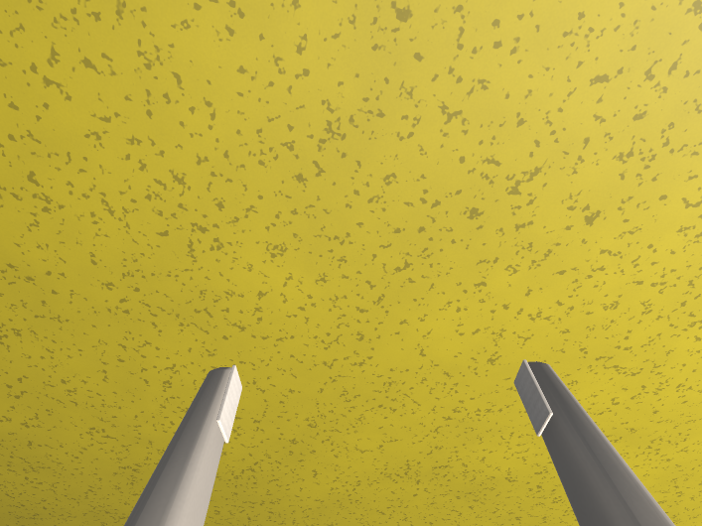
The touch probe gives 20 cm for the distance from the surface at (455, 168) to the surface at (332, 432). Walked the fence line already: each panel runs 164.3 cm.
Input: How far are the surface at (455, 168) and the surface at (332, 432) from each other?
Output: 20 cm
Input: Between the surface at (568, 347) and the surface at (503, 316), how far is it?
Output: 5 cm
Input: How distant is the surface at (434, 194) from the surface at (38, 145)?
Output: 16.2 cm
